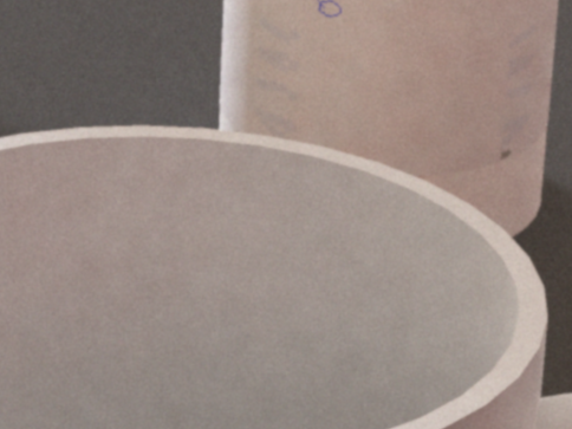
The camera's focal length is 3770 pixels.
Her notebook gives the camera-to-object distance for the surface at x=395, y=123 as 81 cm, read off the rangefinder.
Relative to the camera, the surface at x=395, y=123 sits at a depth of 81 cm.
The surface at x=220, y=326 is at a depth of 62.3 cm.
